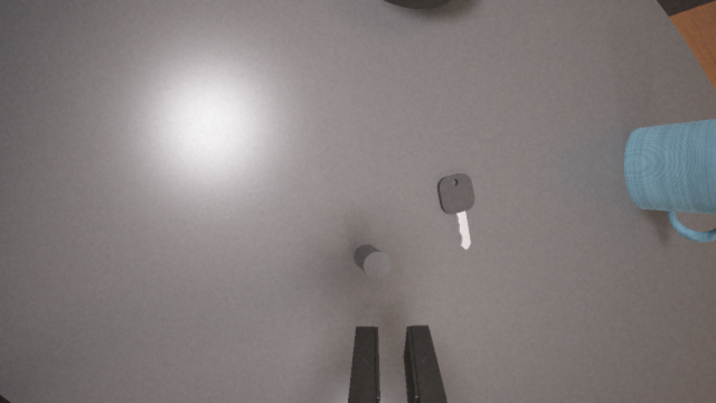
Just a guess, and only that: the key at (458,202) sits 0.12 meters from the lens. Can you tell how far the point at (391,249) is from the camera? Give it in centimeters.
20.5

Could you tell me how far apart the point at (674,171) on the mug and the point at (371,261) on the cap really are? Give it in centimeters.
25.8

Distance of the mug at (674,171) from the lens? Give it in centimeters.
20.3

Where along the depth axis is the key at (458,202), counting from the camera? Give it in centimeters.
21.1

